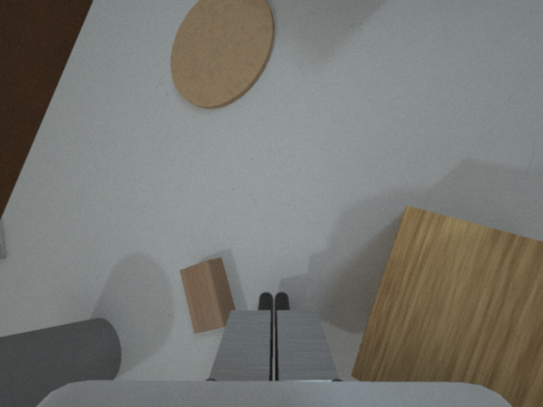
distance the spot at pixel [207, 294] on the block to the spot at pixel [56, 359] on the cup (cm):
11
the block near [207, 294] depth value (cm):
16
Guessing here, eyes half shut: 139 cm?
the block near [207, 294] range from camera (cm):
16
